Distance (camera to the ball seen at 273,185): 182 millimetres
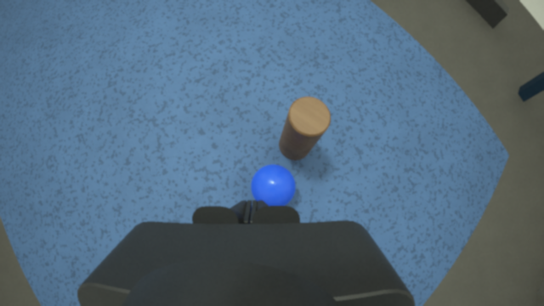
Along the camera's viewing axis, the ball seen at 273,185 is 182 millimetres out.
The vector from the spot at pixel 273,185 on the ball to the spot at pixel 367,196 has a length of 95 millimetres.
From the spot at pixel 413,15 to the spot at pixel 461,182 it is 1567 millimetres.
